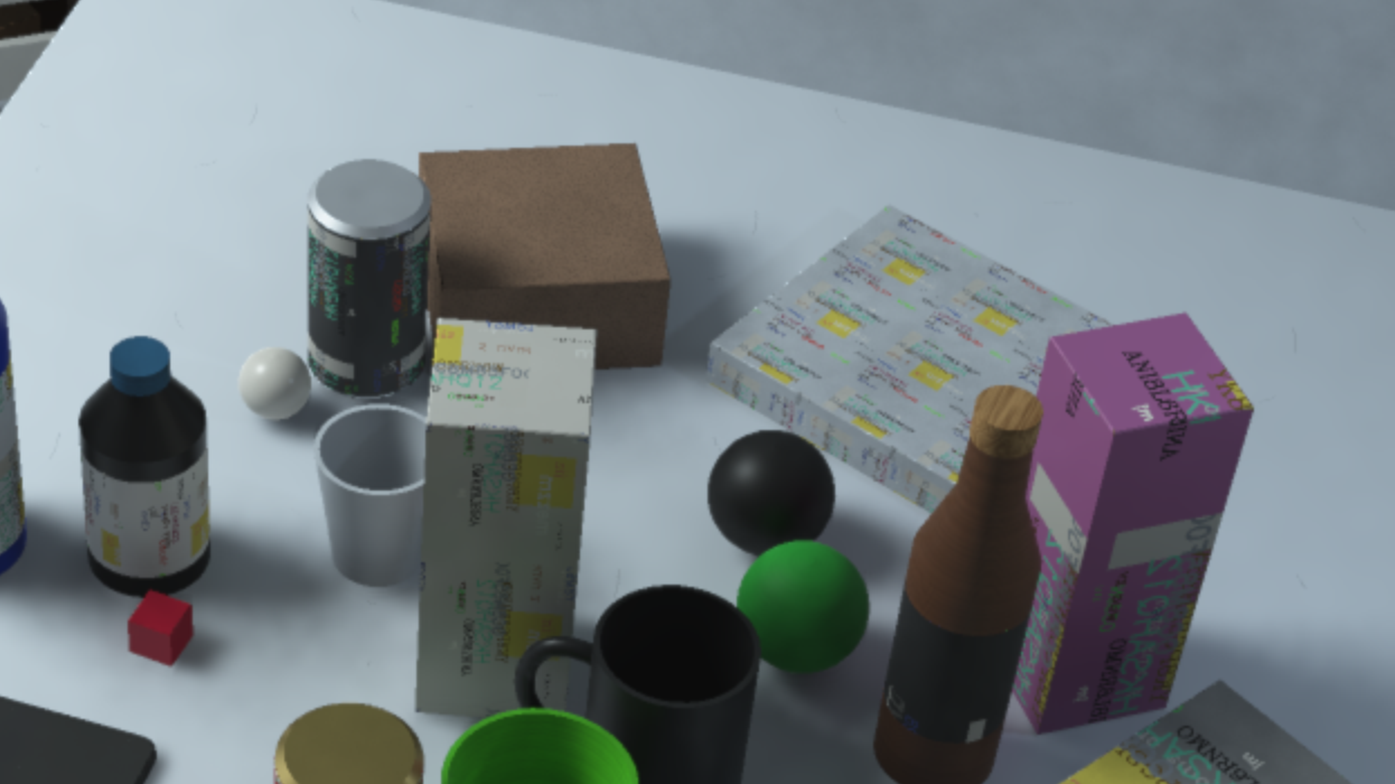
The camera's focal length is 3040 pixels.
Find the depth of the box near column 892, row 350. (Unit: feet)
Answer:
~5.5 feet
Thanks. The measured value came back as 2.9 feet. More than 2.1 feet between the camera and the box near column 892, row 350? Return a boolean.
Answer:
true
